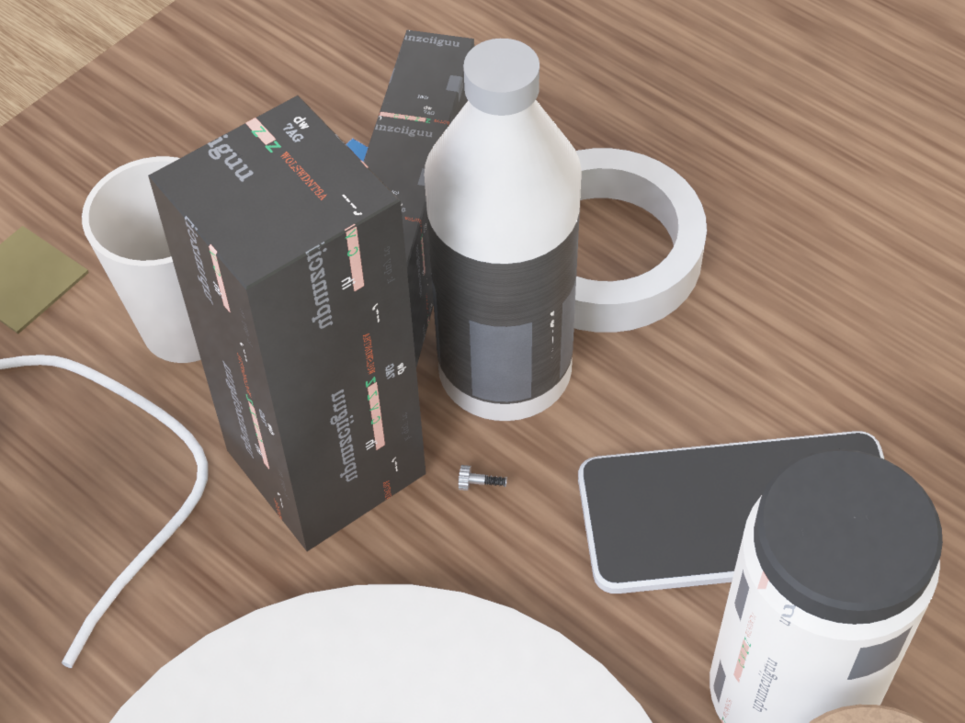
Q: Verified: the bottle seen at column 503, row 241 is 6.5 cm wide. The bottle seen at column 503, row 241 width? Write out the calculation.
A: True span ~ 6.5 cm, as given
No estimate is needed, so the answer is 6.5 cm.
